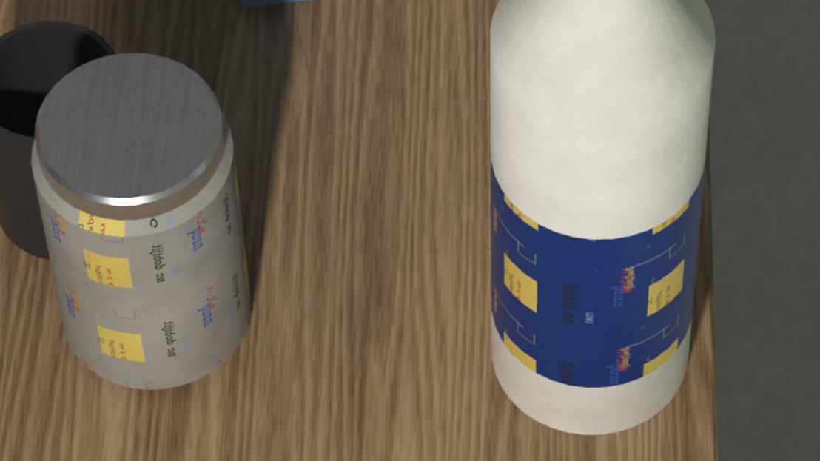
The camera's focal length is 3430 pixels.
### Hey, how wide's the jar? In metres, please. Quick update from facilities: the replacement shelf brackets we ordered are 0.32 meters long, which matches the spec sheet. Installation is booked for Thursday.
0.08

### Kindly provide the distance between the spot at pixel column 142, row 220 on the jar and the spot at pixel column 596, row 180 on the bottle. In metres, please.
0.2

